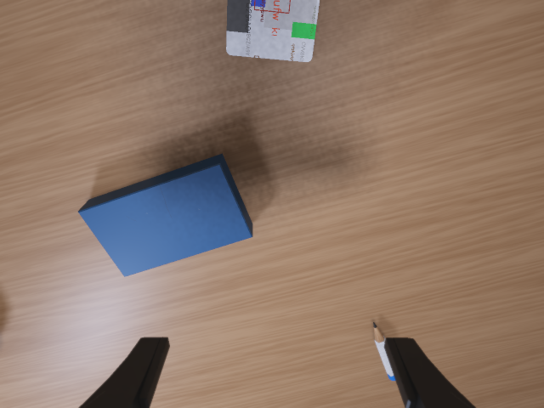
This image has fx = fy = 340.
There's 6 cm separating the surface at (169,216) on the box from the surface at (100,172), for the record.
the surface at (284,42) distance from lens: 21 cm
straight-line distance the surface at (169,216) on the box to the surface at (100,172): 6 cm
